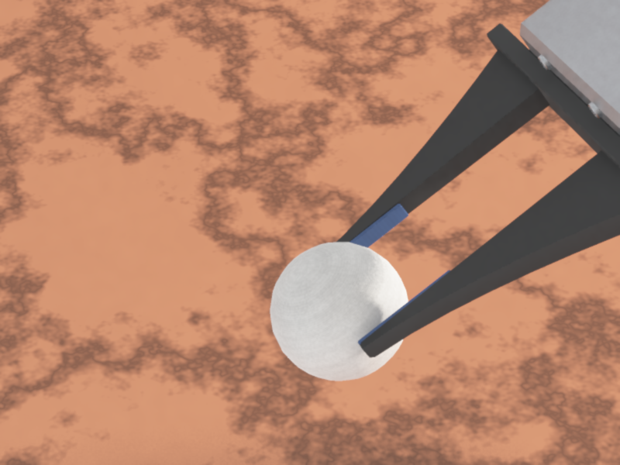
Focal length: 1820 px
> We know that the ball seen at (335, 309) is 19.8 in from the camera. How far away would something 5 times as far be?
99 in
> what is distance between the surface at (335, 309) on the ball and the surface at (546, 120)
23.1 in
